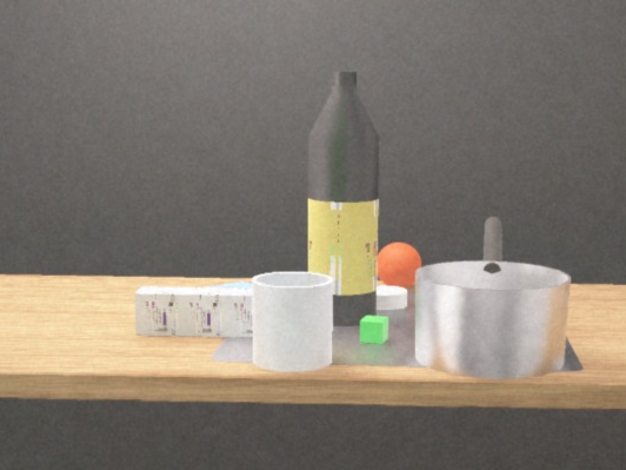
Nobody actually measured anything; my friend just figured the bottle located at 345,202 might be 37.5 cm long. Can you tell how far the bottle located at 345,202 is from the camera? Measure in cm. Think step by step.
Actual span ~ 31.1 cm
Edges: (343, 72), (343, 325)
Apparent span = 325 - 72 = 253 px
Focal length ~ 1080 px
Depth = focal length * actual span / apparent span = 1080 * 31.1 / 253 = 132.8 cm
